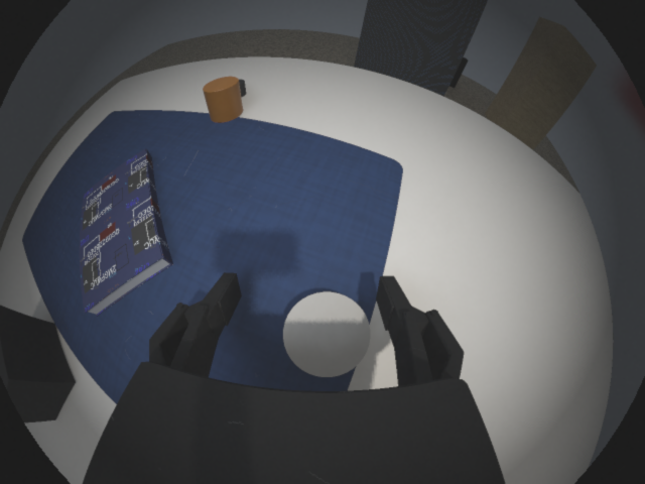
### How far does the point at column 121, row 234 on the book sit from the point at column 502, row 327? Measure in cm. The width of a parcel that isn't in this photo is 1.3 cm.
~41 cm.

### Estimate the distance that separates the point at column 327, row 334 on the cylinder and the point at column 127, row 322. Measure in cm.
~18 cm.

